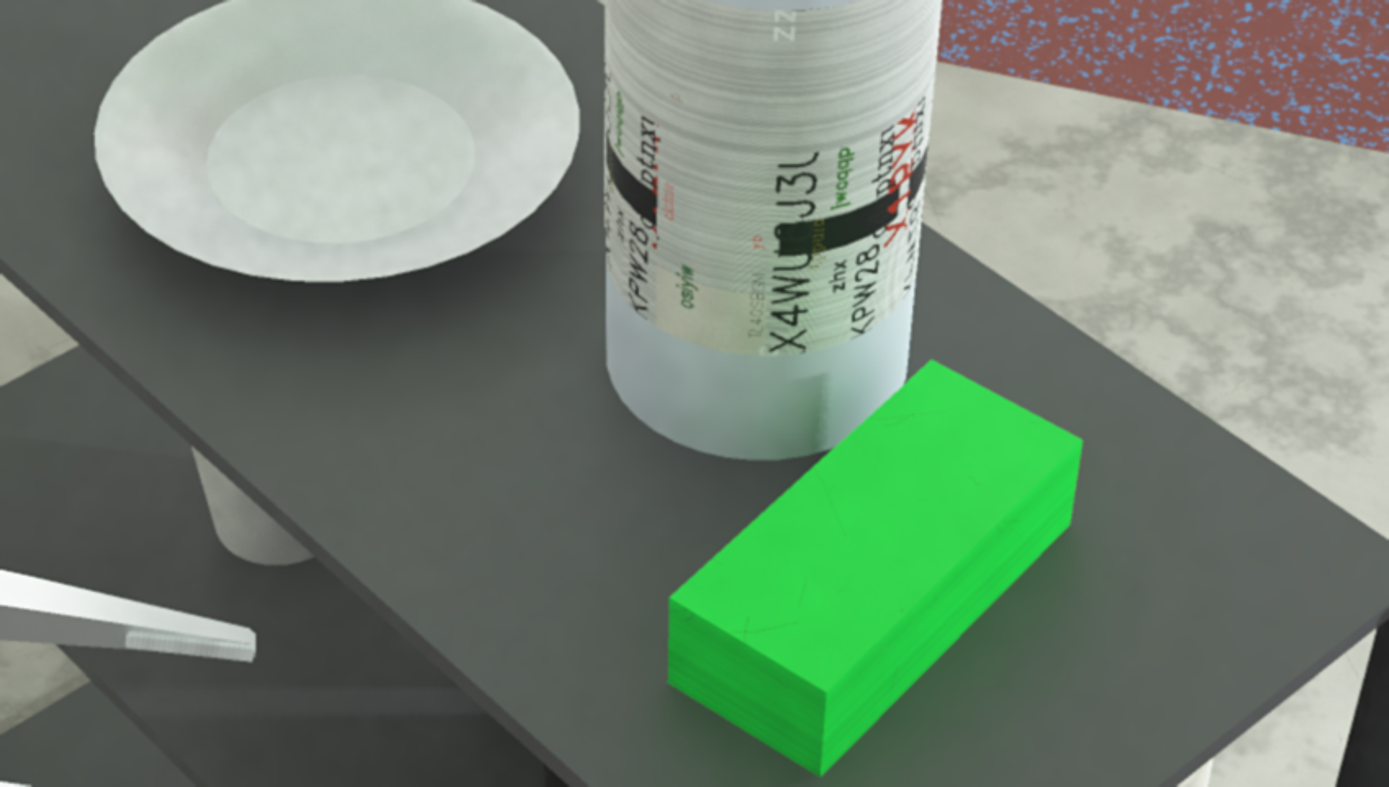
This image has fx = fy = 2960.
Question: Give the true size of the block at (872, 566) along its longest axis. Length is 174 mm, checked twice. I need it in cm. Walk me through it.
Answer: Real span ~ 17.4 cm (from the question)
No estimate is needed, so the answer is 17.4 cm.
